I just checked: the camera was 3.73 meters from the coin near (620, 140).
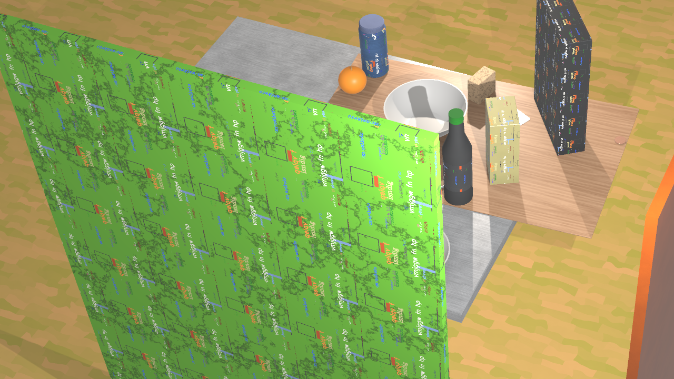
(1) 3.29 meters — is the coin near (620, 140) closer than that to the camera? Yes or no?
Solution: No.
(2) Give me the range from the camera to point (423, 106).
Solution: 3.9 meters.
